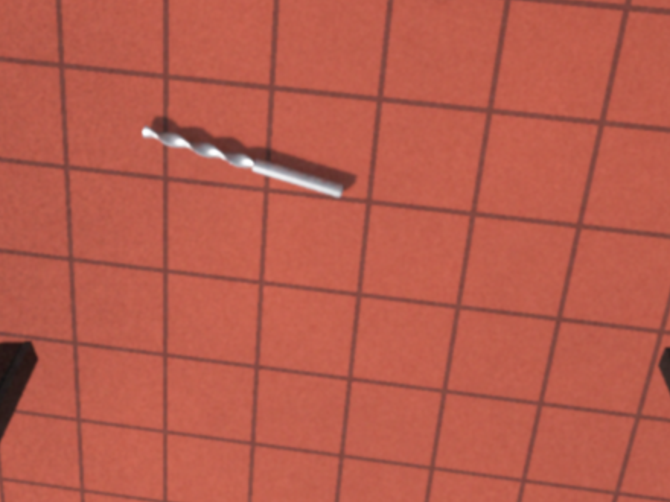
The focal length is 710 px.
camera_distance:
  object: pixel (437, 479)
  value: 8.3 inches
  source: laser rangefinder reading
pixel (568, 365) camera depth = 7.5 inches
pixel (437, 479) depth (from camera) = 8.3 inches
